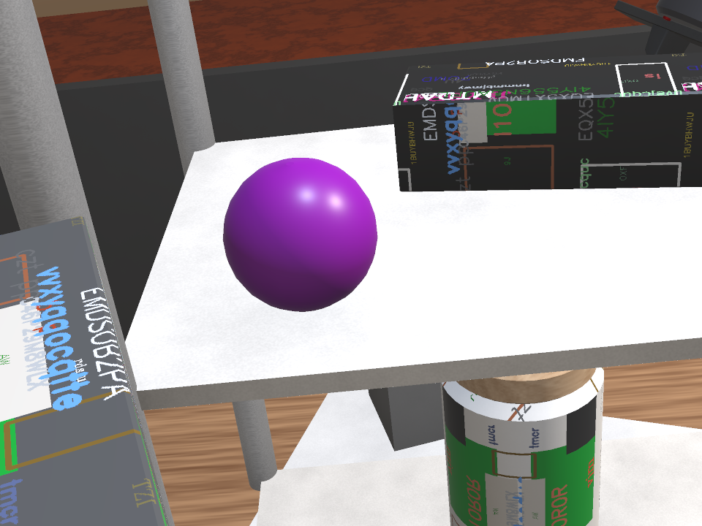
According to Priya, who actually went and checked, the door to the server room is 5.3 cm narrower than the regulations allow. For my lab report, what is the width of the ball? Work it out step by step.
Distance from the camera: about 26.6 cm
Edges: (223, 234), (376, 234)
Size in pixels = 376 - 223 = 153 px
Focal length: about 910 px
True size = distance from the camera * size in pixels / focal length = 26.6 * 153 / 910 = 4.5 cm
